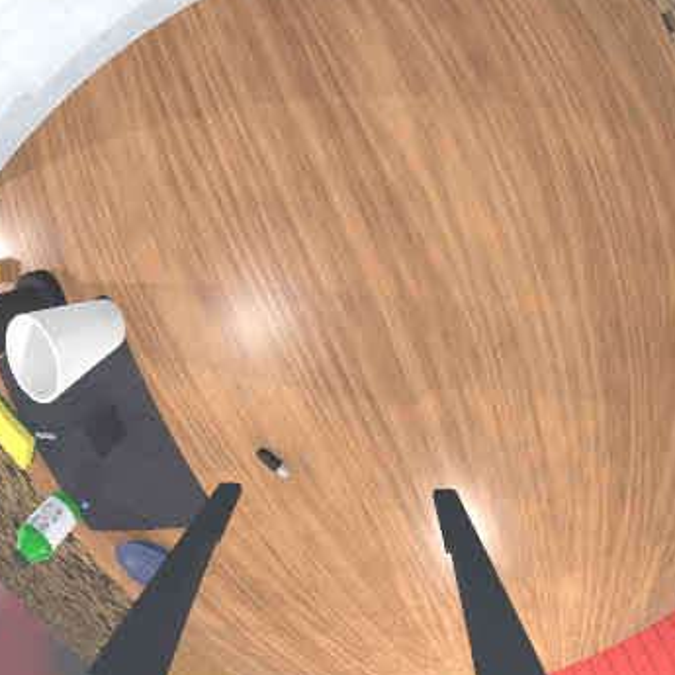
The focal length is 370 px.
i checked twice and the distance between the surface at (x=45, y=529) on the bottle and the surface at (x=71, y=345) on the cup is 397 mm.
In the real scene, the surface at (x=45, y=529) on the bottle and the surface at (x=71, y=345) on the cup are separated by 397 mm, point to point.
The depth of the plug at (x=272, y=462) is 397 mm.
